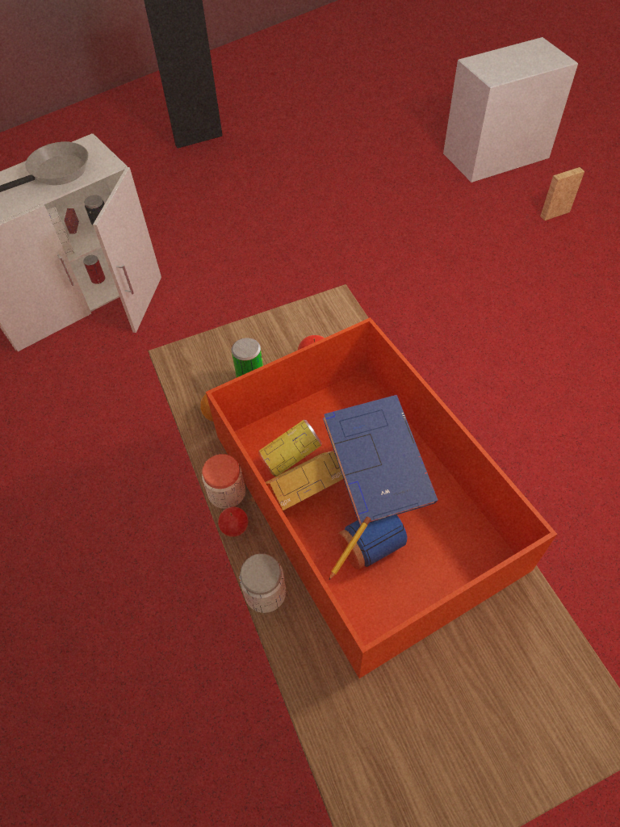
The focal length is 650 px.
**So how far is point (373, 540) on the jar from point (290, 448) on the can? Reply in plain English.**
Close to 0.25 meters.

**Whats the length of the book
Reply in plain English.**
I'd say 0.23 meters.

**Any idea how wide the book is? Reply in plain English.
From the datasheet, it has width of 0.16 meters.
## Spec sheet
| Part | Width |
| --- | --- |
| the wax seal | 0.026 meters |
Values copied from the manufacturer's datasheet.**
That's given as 0.16 meters.

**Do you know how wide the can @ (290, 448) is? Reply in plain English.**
0.06 meters

